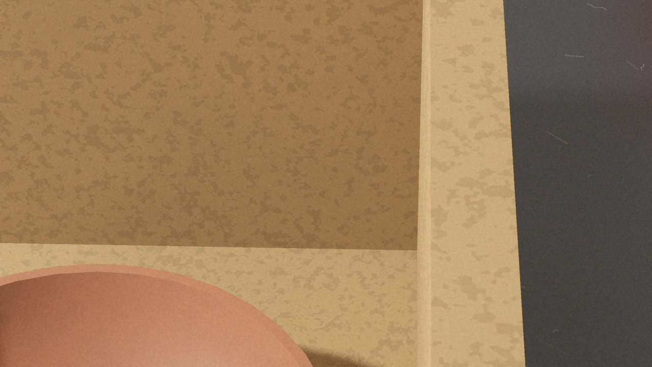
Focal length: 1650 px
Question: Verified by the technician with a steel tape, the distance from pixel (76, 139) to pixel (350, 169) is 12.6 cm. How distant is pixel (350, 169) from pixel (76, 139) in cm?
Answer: No need to estimate: it's 12.6 cm.

